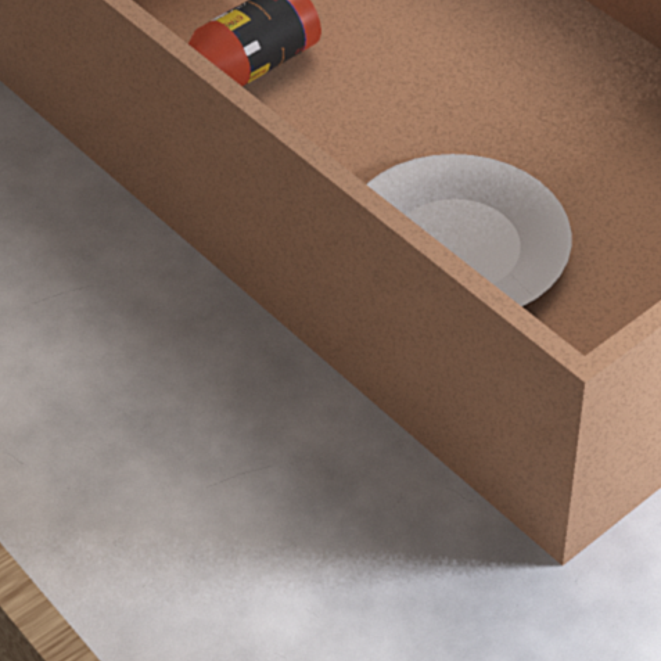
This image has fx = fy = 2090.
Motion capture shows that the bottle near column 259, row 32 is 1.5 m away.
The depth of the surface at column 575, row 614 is 1.23 m.
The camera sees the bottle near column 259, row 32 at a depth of 1.5 m.
